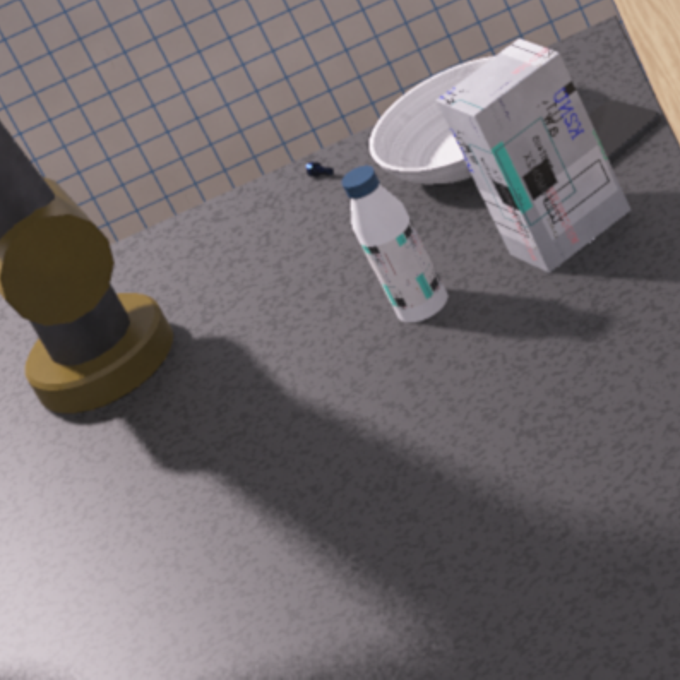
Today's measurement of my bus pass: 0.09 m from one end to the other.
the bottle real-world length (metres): 0.15
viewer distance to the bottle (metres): 2.59
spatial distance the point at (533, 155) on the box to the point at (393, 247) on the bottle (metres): 0.14
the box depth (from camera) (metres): 2.57
